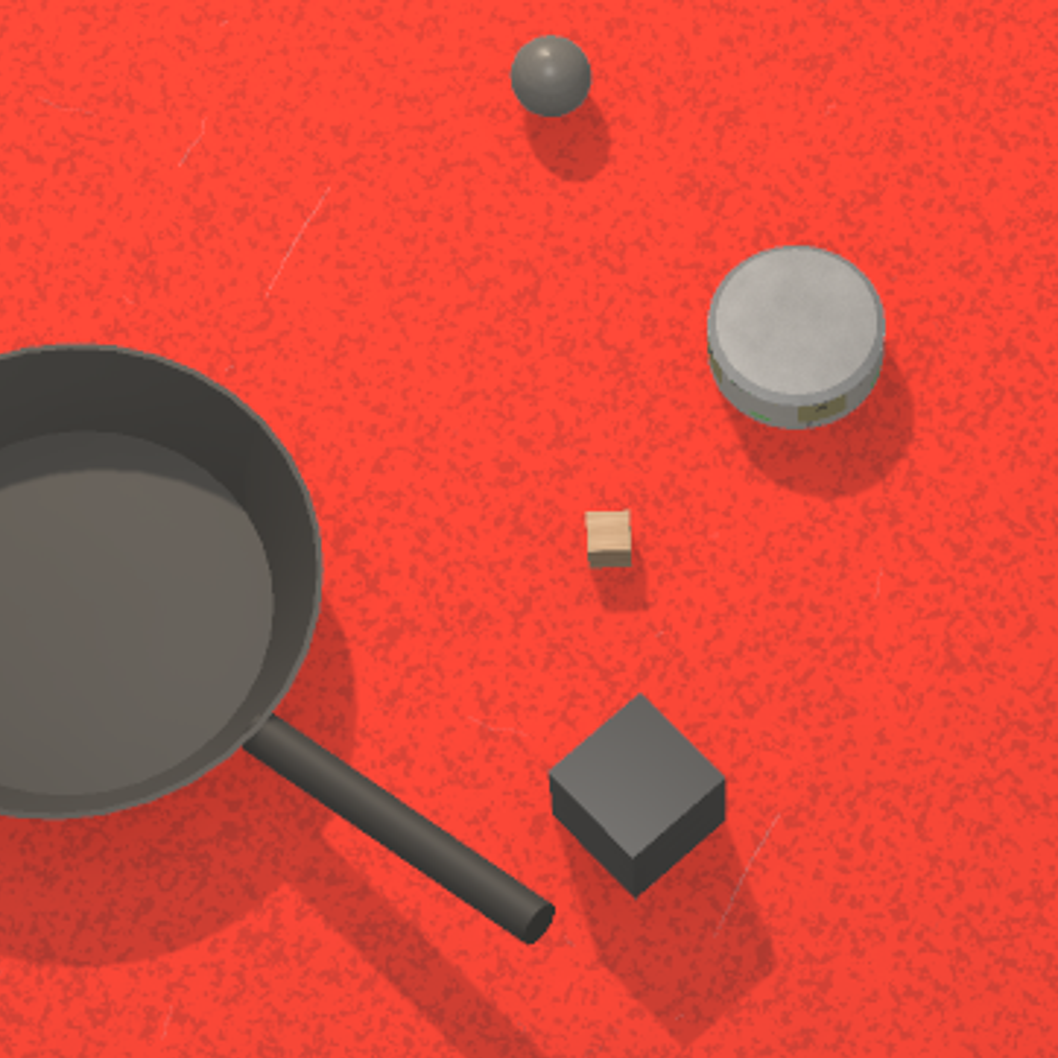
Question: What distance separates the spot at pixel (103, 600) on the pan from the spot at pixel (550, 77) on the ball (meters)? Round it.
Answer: Around 0.3m.

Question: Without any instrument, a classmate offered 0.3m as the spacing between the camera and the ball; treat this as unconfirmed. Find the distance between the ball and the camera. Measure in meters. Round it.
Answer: Around 2.3m.

